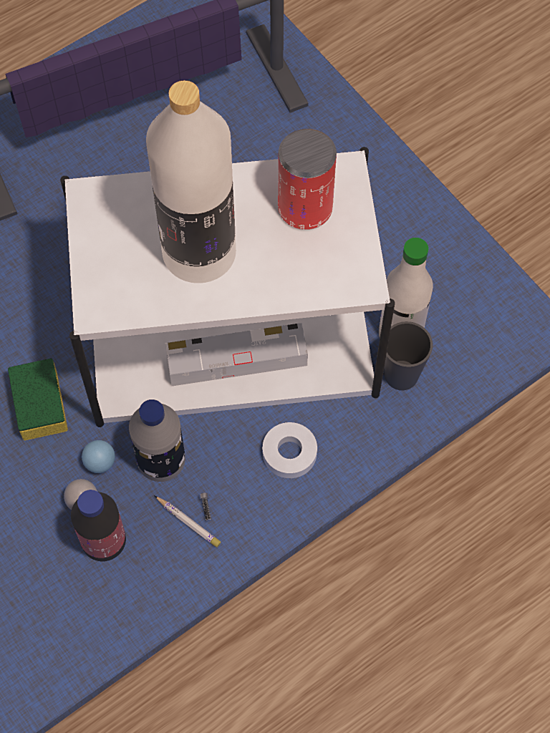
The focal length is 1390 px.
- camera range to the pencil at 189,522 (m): 1.8
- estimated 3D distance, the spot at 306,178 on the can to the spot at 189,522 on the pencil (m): 0.5
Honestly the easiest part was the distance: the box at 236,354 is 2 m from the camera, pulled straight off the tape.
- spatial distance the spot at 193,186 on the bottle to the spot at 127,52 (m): 0.6
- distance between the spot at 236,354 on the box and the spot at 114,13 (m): 1.7
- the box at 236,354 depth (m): 2
